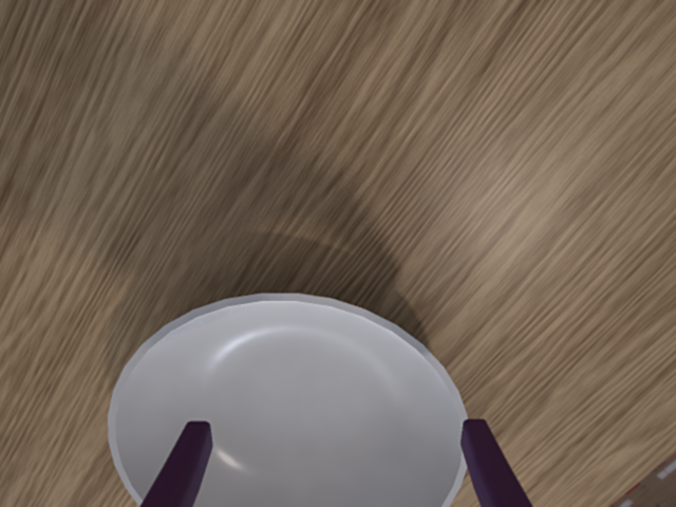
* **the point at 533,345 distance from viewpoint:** 21.8 centimetres
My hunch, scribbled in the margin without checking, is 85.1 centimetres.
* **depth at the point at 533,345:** 21.8 centimetres
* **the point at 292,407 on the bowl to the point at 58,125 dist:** 14.6 centimetres
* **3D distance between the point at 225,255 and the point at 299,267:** 3 centimetres
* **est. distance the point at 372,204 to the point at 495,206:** 4.7 centimetres
